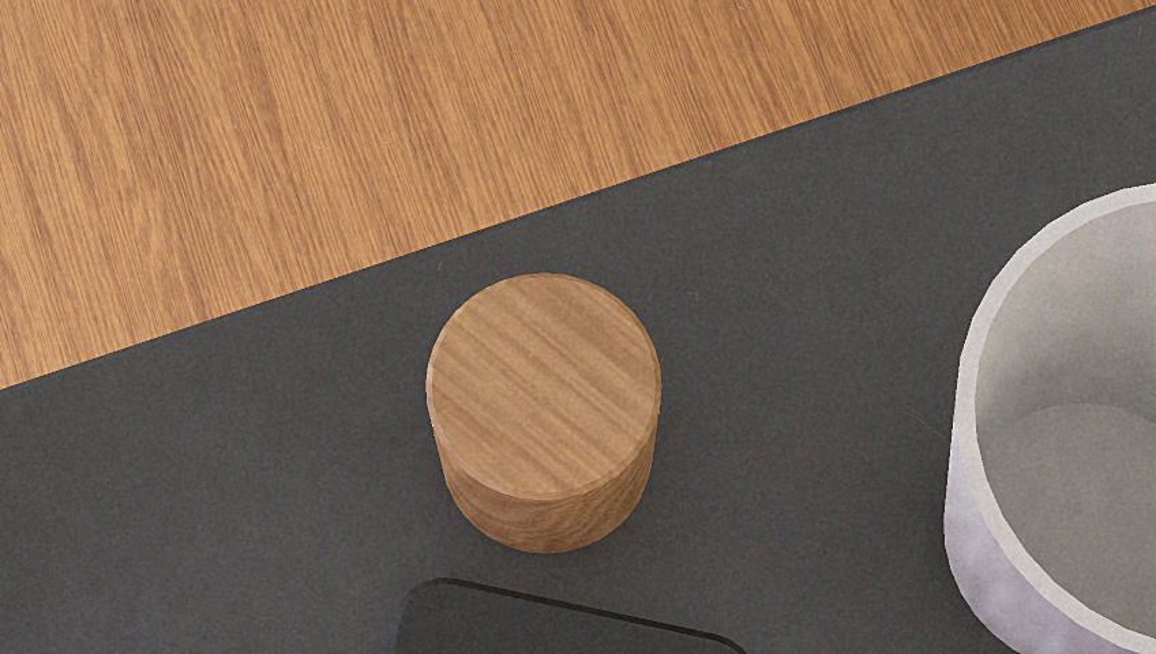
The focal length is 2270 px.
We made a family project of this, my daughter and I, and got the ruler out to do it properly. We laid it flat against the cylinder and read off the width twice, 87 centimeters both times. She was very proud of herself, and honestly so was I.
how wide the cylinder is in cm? About 4.1 centimeters, going by the photo. Is 87 centimeters a typo?
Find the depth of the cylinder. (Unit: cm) 40.3 centimeters
